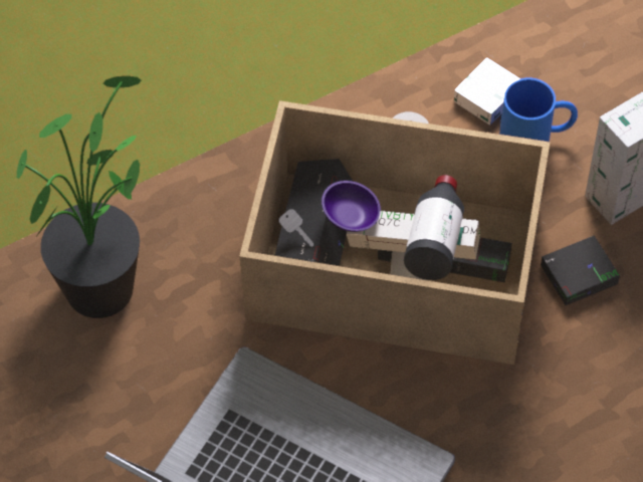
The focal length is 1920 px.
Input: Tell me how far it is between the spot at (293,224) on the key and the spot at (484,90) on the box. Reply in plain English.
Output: The segment joining the spot at (293,224) on the key and the spot at (484,90) on the box has a length of 0.4 meters.
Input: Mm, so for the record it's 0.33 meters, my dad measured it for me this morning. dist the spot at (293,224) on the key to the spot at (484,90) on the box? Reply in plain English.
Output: The segment joining the spot at (293,224) on the key and the spot at (484,90) on the box has a length of 0.33 meters.
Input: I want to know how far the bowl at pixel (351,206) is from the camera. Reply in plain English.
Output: The bowl at pixel (351,206) sits 2.18 meters from the camera.
